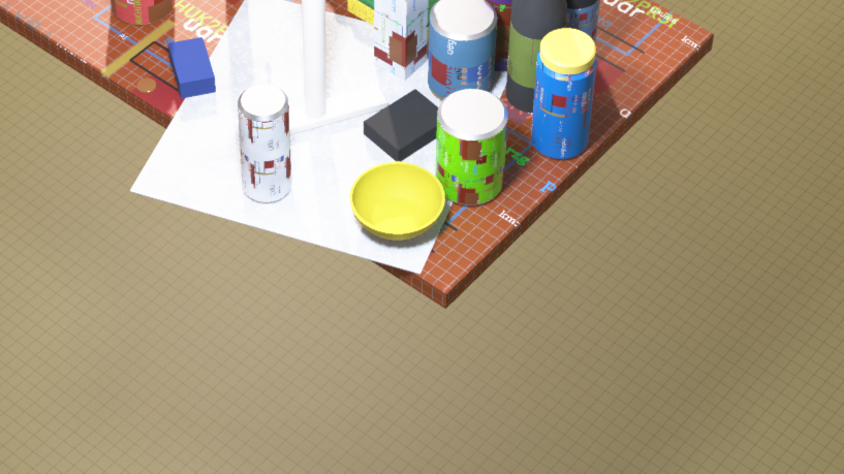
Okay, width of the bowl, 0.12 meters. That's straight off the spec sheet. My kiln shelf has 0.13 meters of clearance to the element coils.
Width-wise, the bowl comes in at 0.12 meters.
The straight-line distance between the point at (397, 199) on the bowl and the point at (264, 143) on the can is 0.2 meters.
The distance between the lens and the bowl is 2.78 meters.
